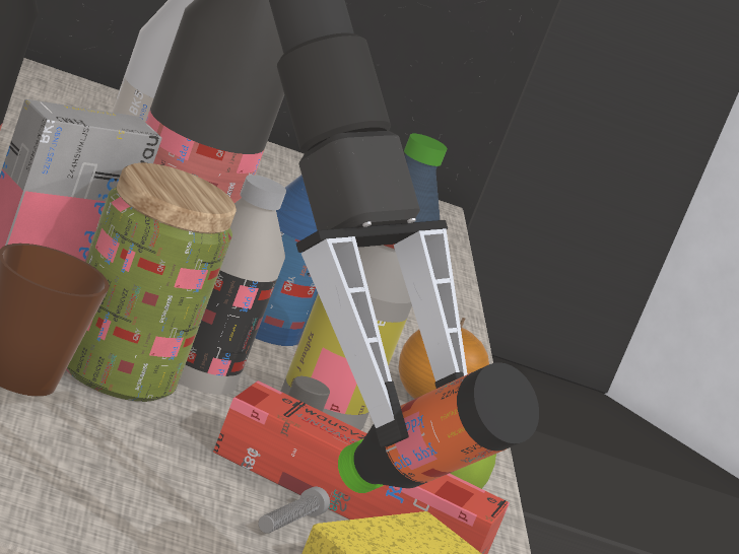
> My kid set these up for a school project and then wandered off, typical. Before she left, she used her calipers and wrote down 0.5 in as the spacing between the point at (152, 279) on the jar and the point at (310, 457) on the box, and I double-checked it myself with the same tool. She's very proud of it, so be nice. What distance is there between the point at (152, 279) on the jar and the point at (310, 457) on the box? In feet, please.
It looks closer to 0.5 feet, so I'd double-check that 0.5 in.
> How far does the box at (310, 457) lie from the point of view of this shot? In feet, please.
5.3 feet
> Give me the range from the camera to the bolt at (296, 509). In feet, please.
5.1 feet
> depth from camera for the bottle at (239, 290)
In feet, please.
5.6 feet
